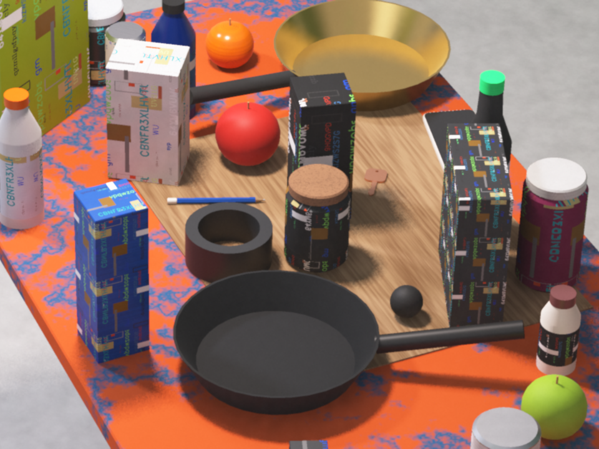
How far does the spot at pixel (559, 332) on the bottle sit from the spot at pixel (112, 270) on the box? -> Approximately 1.7 feet.
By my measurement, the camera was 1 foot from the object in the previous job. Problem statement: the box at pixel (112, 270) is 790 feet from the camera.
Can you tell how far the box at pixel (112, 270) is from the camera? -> Roughly 9.9 feet. The 790 feet figure must have the wrong number or unit.
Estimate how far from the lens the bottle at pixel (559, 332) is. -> Approximately 10.1 feet.
